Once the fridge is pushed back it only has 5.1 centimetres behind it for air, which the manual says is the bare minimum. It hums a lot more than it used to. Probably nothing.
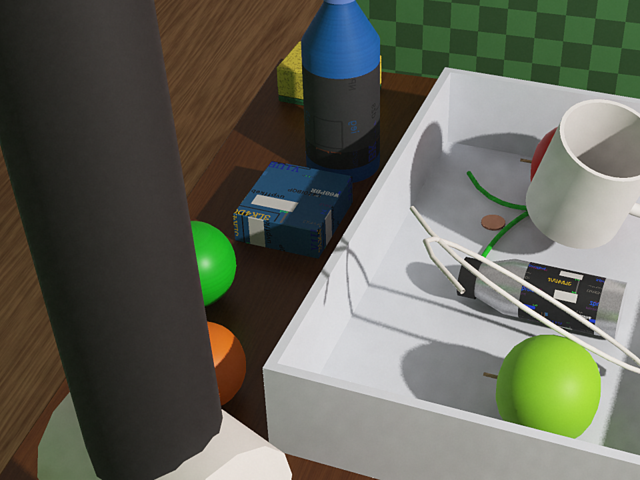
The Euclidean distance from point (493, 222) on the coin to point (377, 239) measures 11.6 centimetres.
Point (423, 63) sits 143.7 centimetres from the camera.
